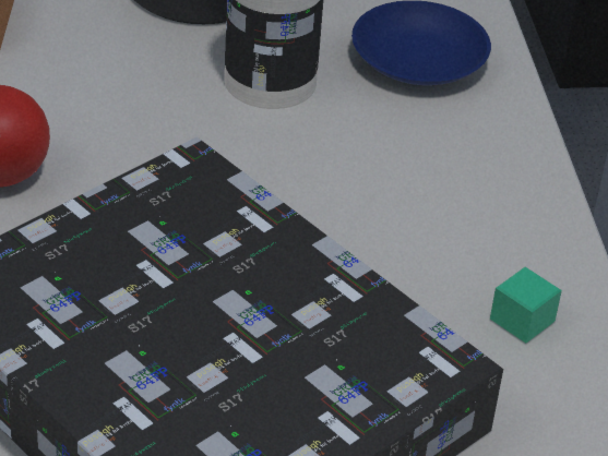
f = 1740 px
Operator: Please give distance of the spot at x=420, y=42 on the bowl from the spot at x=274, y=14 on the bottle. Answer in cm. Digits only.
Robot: 15.6
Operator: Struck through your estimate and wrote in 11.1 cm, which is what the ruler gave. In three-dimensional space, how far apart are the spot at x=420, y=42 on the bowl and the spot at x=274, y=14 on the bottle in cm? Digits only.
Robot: 11.1
